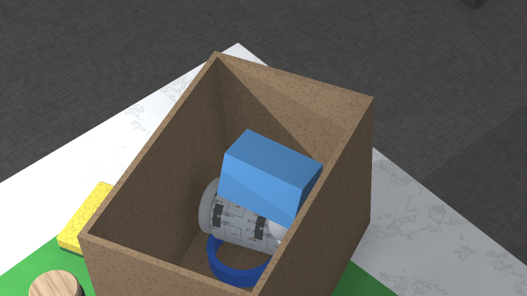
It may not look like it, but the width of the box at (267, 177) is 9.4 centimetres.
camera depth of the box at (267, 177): 106.2 centimetres
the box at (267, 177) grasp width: 9.4 centimetres
